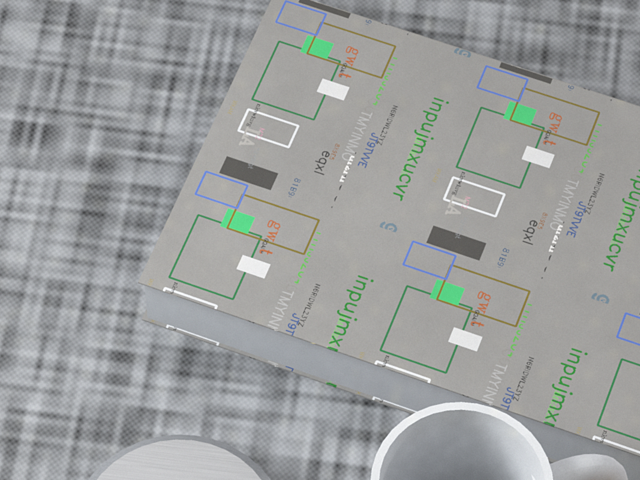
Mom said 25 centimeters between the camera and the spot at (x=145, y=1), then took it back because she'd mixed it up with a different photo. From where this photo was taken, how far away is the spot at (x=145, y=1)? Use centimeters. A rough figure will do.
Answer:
approx. 120 centimeters
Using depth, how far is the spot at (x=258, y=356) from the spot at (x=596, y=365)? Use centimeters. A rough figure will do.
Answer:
approx. 14 centimeters
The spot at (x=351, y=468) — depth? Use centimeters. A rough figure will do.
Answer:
approx. 109 centimeters
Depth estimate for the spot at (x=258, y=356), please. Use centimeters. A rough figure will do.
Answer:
approx. 111 centimeters
